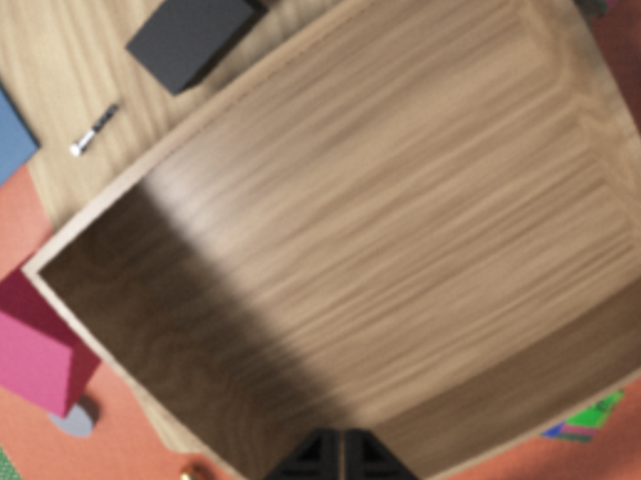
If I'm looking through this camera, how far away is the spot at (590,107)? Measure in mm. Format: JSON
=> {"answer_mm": 199}
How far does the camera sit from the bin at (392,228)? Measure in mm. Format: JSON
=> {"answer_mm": 269}
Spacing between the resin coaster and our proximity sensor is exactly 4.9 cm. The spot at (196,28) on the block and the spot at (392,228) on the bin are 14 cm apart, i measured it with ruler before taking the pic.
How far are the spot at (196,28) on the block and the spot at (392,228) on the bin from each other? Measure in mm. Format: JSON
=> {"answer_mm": 140}
